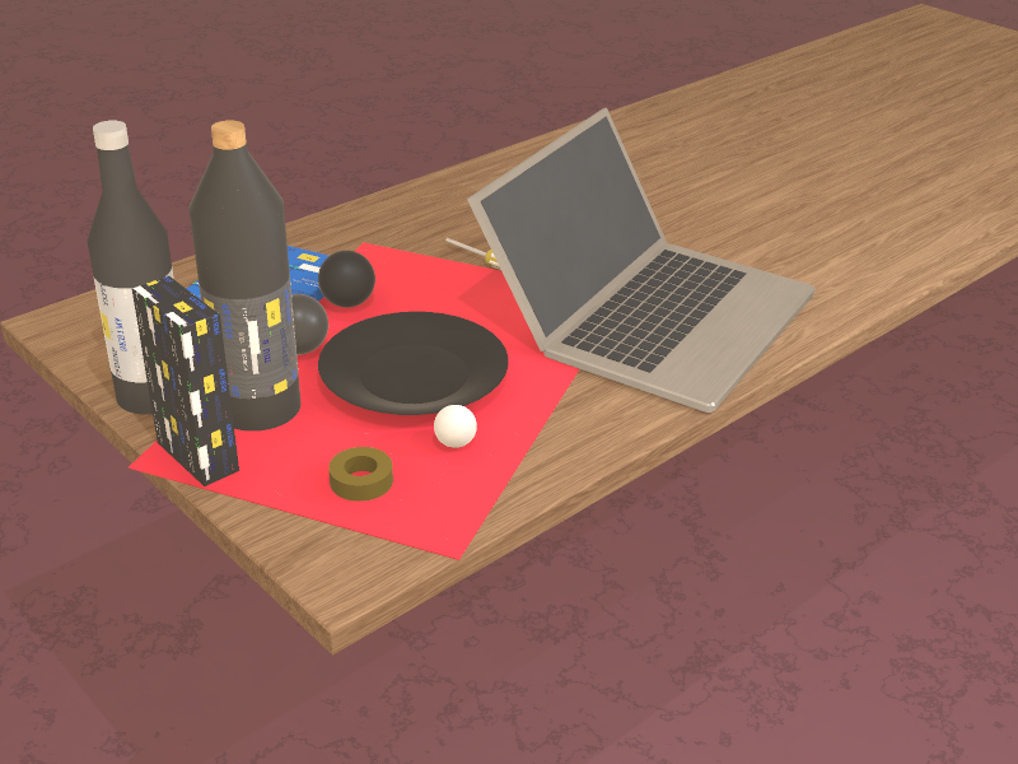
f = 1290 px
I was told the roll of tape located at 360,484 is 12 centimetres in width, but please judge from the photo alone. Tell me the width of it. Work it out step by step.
Depth ≈ 122.8 cm
Opposite edges: (330, 474), (392, 474)
Apparent span = 392 − 330 = 62 px
Physical span = depth × apparent span ÷ focal length = 122.8 × 62 ÷ 1290 = 5.9 cm
